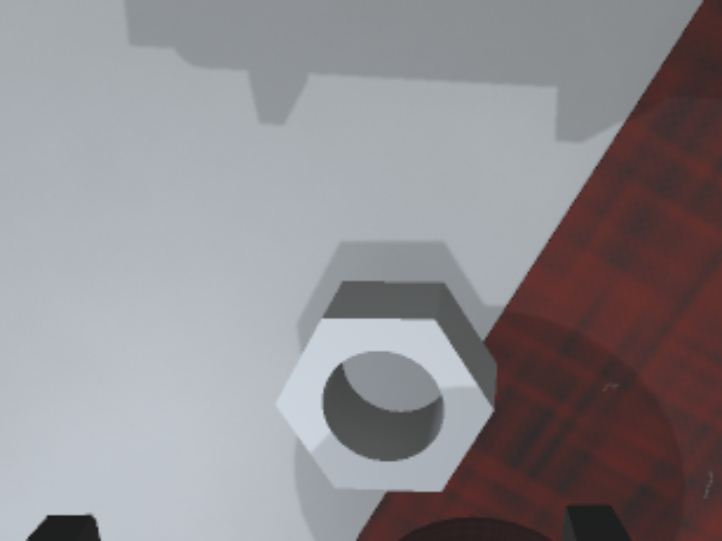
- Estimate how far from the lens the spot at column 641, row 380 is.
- 187 millimeters
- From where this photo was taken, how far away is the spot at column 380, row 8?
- 171 millimeters
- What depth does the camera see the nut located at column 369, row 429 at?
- 191 millimeters
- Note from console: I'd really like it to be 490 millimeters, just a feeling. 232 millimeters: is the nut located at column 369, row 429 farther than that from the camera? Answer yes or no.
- No
